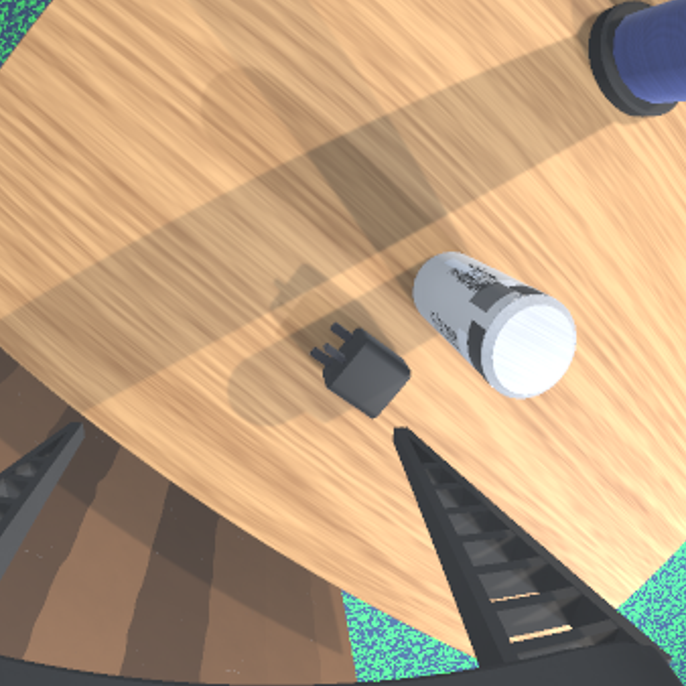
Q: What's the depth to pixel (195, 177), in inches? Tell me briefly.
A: Pixel (195, 177) sits 13 inches from the camera.
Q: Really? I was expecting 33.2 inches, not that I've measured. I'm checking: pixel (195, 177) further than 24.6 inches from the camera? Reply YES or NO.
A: NO
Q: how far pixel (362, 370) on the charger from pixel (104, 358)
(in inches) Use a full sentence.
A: The Euclidean distance from pixel (362, 370) on the charger to pixel (104, 358) measures 7.1 inches.
